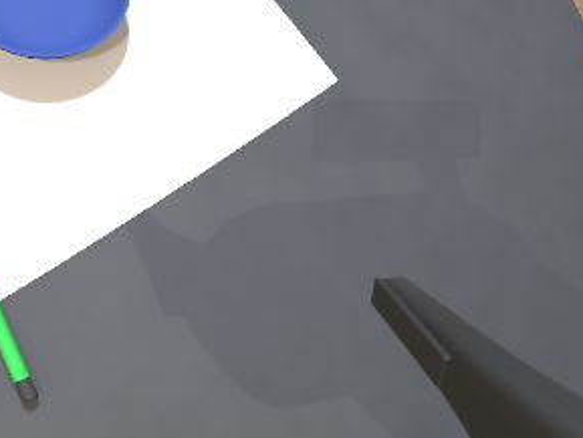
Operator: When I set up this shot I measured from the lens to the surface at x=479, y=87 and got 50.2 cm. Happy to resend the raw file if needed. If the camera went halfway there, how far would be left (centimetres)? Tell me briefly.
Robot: It works out to 25.1 cm.
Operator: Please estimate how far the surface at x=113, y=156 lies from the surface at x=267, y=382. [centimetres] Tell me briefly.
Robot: I get 16.5 cm.
